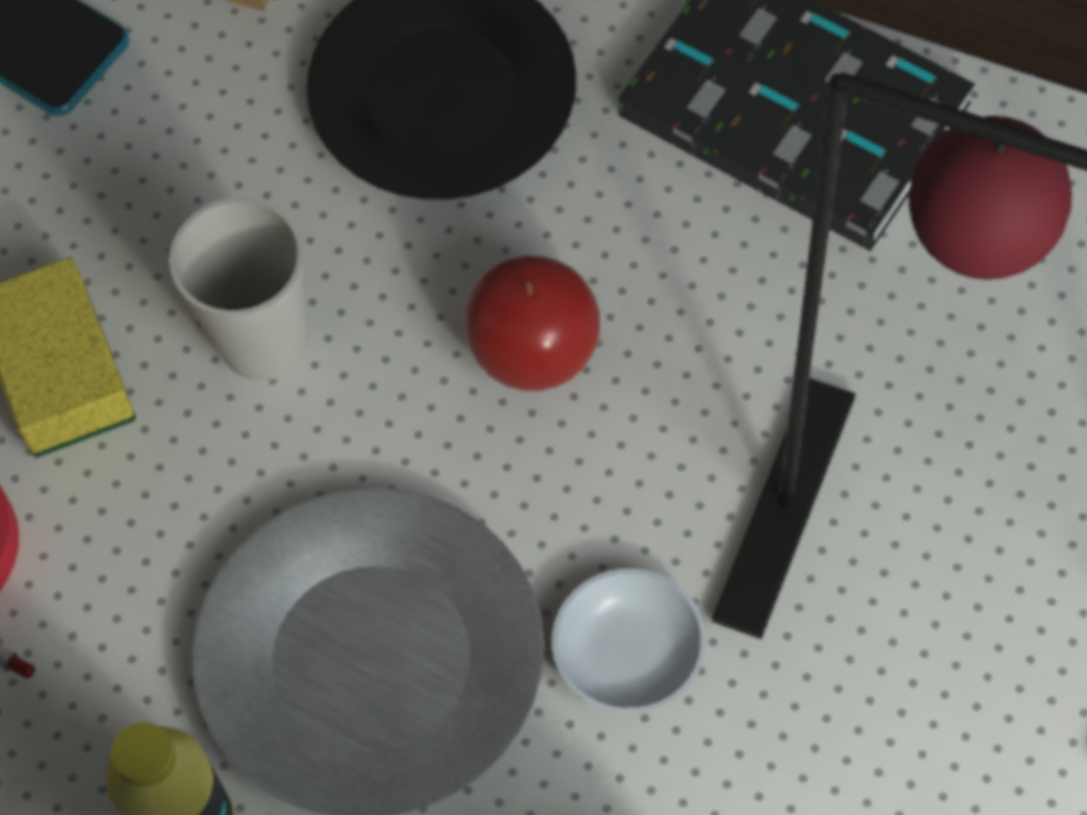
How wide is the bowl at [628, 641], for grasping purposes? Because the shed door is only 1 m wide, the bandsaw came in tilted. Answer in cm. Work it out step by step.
Depth ≈ 136.1 cm
Edge pixels: (552, 641), (705, 641)
Size in the image = 705 − 552 = 153 px
Focal length ≈ 2450 px
Physical size = depth × size in the image / focal length = 136.1 × 153 / 2450 = 8.5 cm
